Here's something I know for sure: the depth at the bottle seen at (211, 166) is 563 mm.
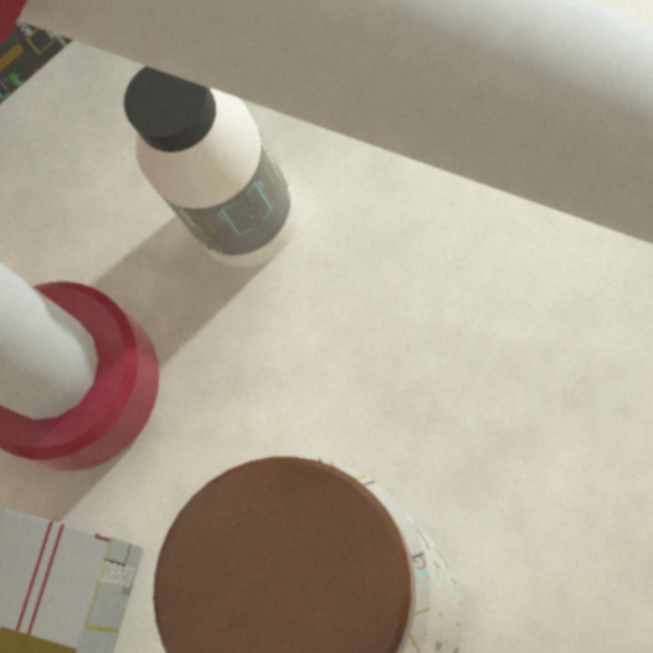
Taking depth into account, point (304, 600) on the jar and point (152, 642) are 224 mm apart.
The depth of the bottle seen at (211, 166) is 563 mm.
